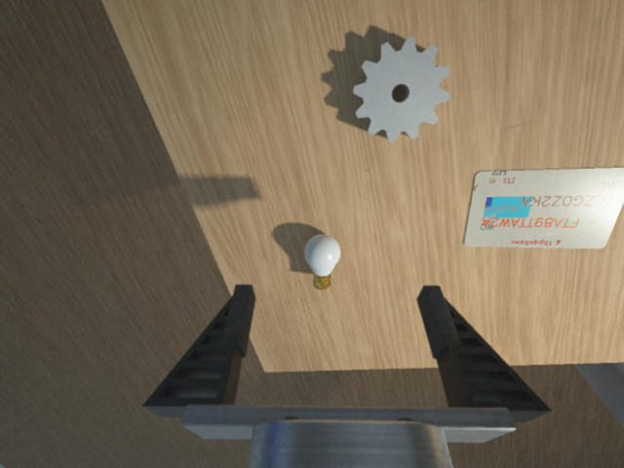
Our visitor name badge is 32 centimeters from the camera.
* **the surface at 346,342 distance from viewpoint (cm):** 26
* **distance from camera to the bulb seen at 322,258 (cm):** 20
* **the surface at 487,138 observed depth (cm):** 17
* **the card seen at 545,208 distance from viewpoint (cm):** 18
